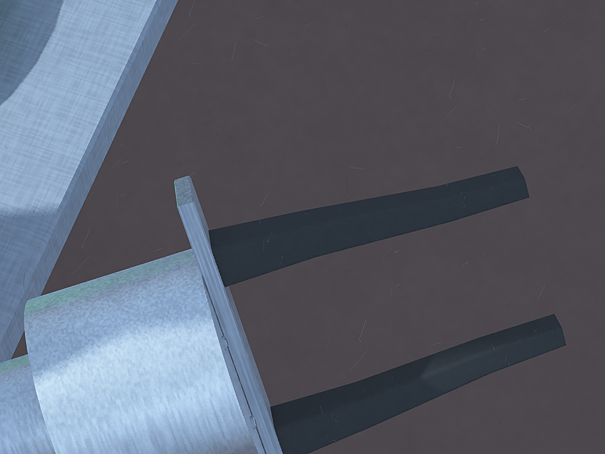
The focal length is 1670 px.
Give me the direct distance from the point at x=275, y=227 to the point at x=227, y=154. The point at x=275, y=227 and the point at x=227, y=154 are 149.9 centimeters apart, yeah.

No need to estimate: it's 149.9 centimeters.

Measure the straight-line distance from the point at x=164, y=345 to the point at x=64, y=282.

144.9 centimeters

